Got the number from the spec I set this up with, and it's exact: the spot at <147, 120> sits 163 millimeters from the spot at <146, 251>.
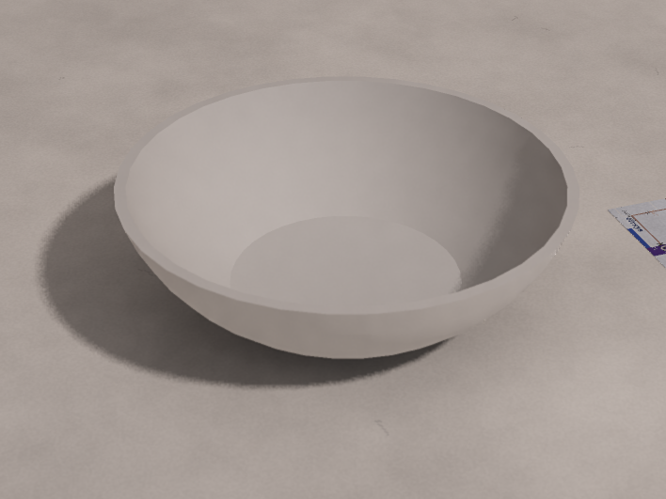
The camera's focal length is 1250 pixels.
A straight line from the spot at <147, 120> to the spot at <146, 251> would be 163 millimeters long.
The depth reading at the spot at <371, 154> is 434 millimeters.
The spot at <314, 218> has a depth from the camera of 427 millimeters.
